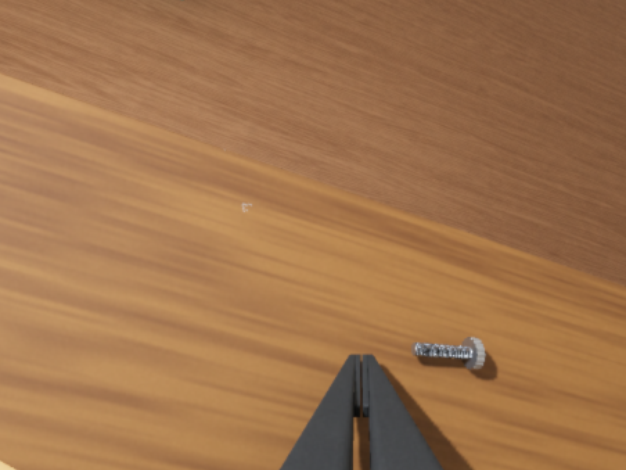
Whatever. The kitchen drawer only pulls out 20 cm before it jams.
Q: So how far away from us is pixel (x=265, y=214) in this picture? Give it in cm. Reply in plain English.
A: The distance from the camera to pixel (x=265, y=214) is 14.4 centimeters.
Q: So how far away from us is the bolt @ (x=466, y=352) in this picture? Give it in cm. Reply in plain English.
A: The depth of the bolt @ (x=466, y=352) is 12.2 centimeters.
